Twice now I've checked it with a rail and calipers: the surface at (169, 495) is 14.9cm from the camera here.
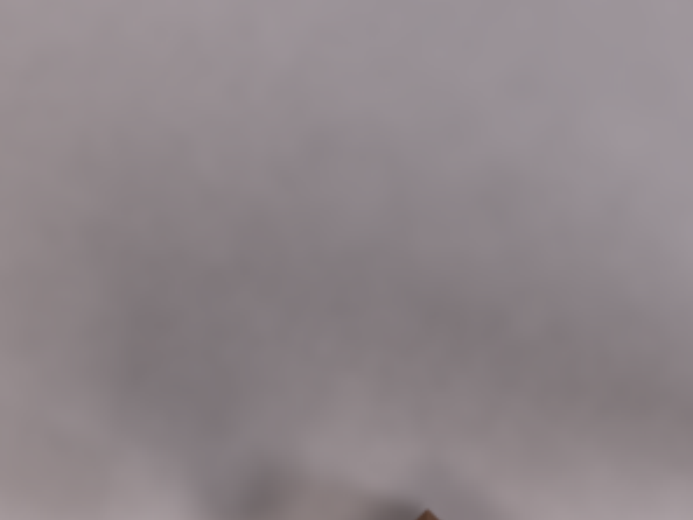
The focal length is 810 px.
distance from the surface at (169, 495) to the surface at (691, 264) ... 10.2cm
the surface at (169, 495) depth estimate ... 14.9cm
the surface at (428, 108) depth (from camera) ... 13.6cm
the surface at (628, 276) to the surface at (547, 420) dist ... 2.9cm
